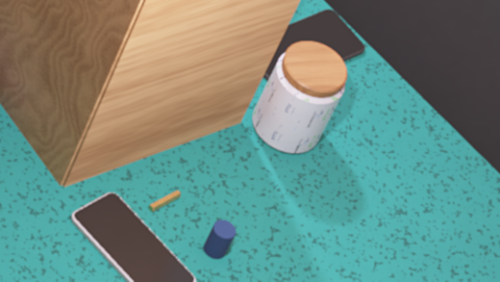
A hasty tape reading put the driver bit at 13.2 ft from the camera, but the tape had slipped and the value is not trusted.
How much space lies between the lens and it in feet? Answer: 12.7
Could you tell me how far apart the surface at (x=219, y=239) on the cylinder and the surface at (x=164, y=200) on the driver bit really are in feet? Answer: 0.3
